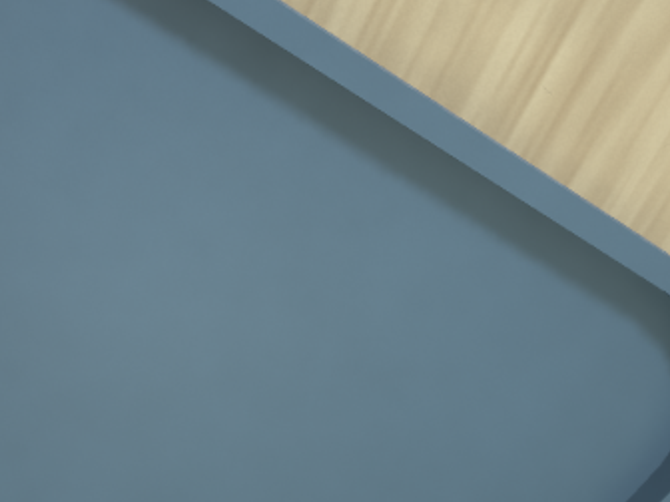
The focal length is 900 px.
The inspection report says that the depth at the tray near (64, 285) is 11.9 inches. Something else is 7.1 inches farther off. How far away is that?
19 inches.
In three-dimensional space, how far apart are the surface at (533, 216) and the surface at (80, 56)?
Roughly 6.4 inches.
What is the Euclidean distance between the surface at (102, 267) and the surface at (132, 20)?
Roughly 3.3 inches.
